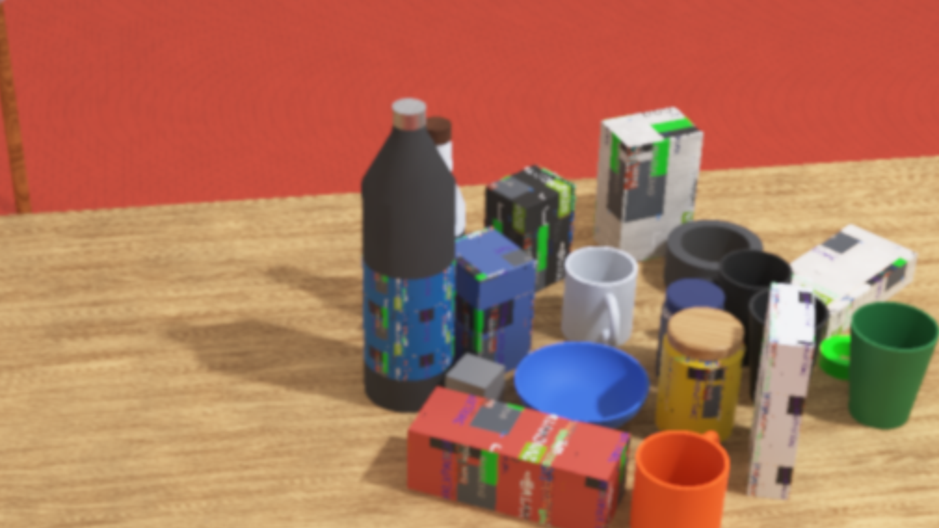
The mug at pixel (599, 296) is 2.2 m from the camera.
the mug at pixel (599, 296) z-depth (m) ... 2.2
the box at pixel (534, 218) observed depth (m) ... 2.28
